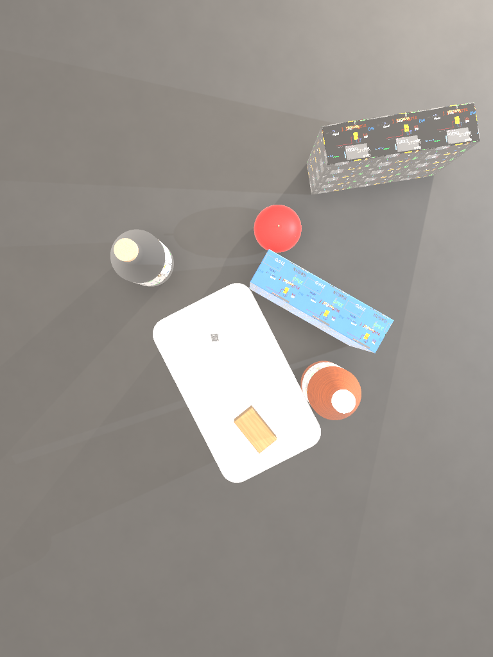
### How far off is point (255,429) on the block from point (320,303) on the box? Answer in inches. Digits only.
8.4

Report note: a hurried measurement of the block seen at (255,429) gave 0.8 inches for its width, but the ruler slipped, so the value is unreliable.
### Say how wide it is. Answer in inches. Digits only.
1.3

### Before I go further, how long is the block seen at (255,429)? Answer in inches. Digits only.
2.4

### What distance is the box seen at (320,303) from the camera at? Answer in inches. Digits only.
44.5

